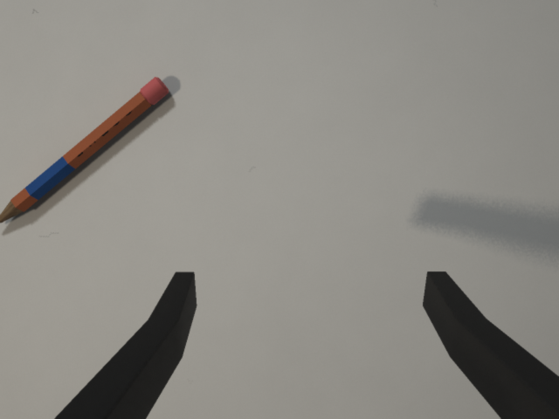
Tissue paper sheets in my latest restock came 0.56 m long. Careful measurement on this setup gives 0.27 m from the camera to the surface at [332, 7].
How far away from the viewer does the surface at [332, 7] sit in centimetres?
27

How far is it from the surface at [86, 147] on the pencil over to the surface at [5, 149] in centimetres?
6.2

